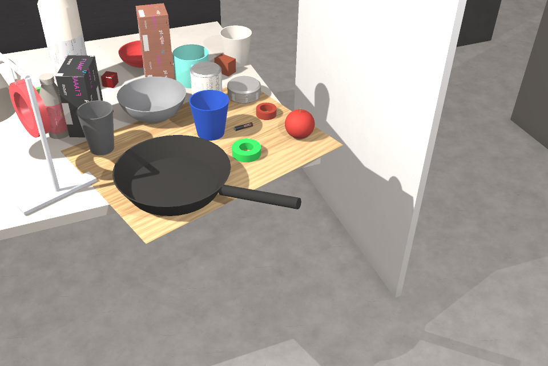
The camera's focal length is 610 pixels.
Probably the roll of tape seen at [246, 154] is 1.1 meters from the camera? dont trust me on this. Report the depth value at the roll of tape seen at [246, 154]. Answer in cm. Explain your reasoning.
True span ≈ 6.3 cm
Opposite edges: (232, 150), (260, 150)
Span in the image = 260 − 232 = 28 px
Depth = focal length × true span ÷ span in the image = 610 × 6.3 ÷ 28 = 137.2 cm
